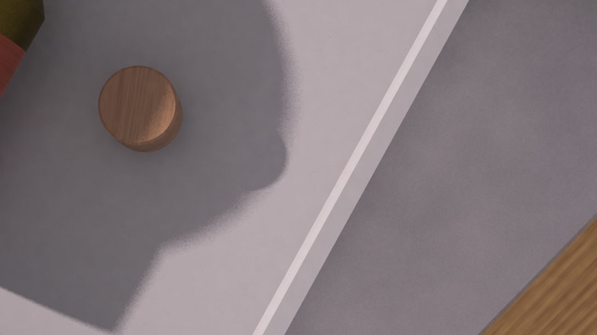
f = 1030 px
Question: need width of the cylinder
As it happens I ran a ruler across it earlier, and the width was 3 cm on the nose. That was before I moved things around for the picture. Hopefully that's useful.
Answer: 3 cm.

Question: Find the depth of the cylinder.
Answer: About 39 cm.

